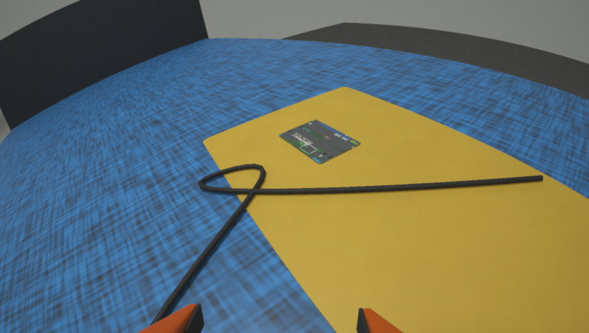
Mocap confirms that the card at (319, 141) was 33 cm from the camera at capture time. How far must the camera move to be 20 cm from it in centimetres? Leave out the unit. 13
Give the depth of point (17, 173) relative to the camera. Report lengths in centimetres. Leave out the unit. 47
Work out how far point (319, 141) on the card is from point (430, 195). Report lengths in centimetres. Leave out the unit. 14.2
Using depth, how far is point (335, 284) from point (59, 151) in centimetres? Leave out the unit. 62.8
